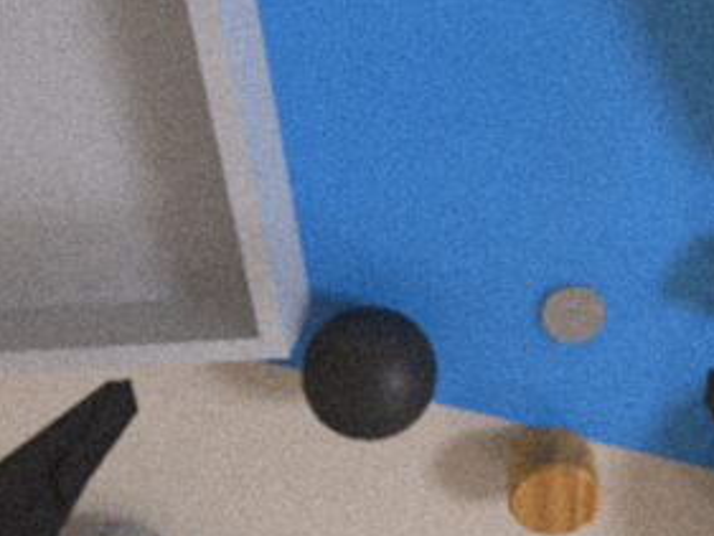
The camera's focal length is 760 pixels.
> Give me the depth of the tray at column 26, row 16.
The camera is 21.4cm from the tray at column 26, row 16.
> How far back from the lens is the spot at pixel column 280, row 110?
Close to 21.6cm.
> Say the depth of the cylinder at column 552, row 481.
Somewhere near 23.1cm.
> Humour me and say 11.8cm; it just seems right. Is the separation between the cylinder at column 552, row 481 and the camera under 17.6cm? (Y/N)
N
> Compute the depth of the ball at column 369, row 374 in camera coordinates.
I'd estimate 20.5cm.
